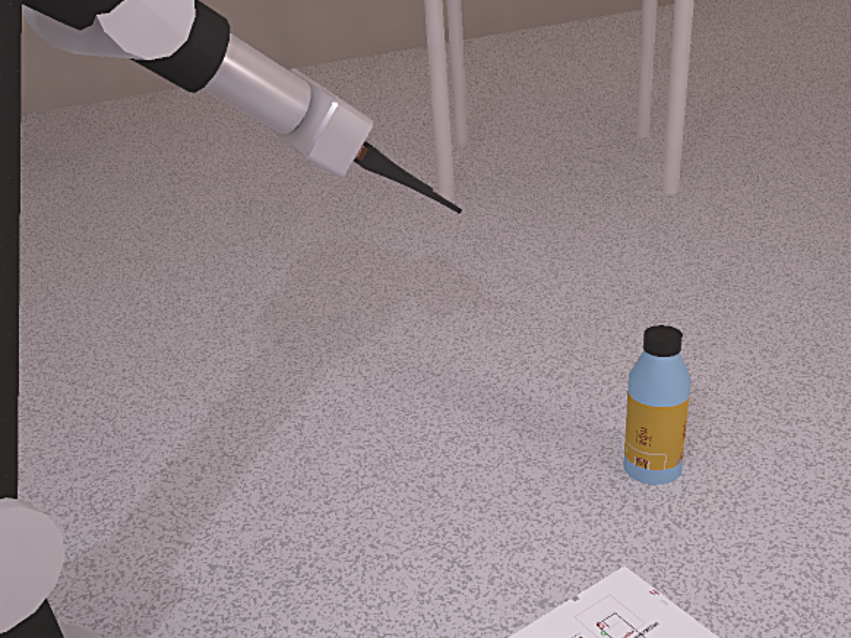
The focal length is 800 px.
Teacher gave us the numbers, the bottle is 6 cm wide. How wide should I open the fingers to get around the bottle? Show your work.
Physical size ~ 6.0 cm (as stated)
Answer: 6.0 cm
